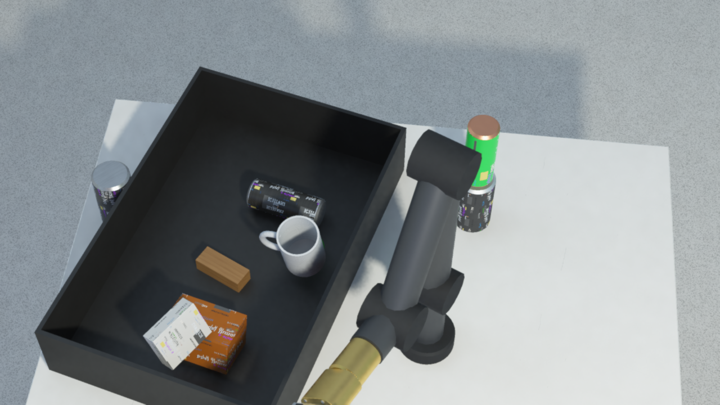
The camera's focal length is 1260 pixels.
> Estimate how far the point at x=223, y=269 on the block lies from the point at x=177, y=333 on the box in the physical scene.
Roughly 0.7ft
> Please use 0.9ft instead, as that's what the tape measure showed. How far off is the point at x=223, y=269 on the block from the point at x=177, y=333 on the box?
0.9ft
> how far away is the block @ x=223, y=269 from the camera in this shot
Roughly 8.9ft
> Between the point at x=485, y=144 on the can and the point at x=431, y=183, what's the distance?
Roughly 1.5ft
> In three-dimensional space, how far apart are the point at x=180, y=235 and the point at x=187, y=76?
Roughly 5.5ft
